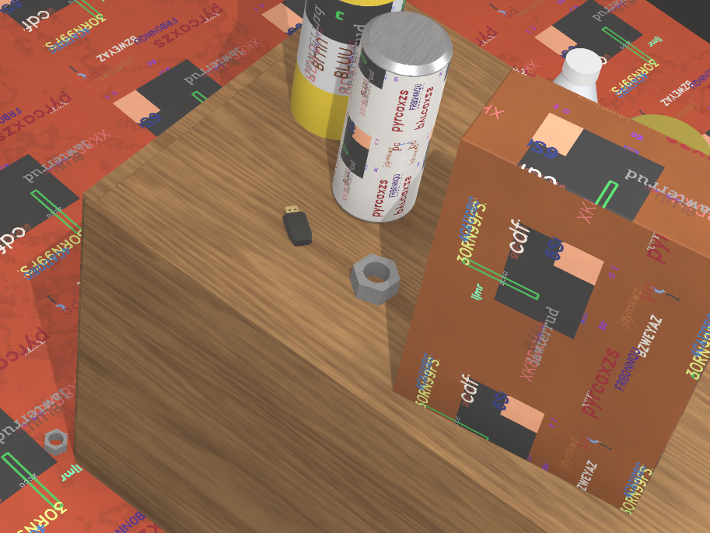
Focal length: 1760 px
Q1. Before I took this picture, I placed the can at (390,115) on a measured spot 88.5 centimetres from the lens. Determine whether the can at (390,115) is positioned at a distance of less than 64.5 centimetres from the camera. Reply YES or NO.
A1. NO

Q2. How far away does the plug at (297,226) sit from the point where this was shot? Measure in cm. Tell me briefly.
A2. Depth: 93.4 centimetres.

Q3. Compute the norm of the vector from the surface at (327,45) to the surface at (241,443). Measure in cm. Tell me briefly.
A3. 22.4 centimetres

